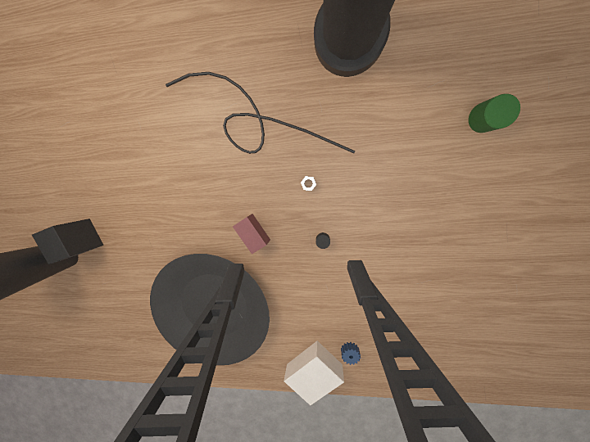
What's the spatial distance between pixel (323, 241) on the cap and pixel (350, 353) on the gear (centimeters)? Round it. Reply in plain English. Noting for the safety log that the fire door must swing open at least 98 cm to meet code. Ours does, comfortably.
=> Estimated: 19 cm.
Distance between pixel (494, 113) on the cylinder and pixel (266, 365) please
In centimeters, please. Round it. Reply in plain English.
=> Close to 50 cm.
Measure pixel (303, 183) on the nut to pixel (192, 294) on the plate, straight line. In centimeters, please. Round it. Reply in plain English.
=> That's roughly 27 cm.
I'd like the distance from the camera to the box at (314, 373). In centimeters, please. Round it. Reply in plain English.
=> 36 cm from the camera.
